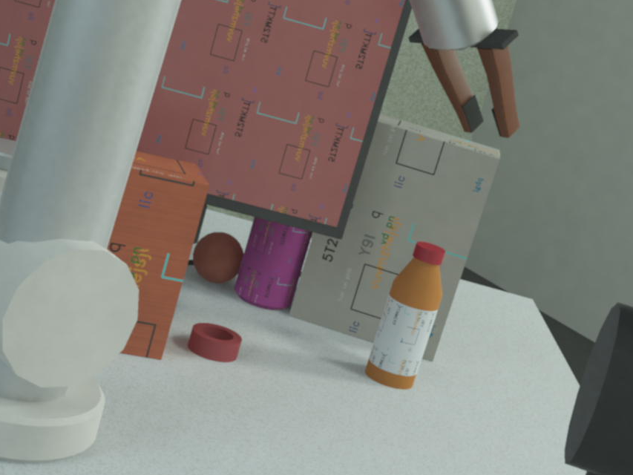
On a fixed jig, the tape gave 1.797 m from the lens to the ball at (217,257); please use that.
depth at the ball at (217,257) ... 1.797 m
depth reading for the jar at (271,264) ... 1.765 m
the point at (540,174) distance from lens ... 6.071 m
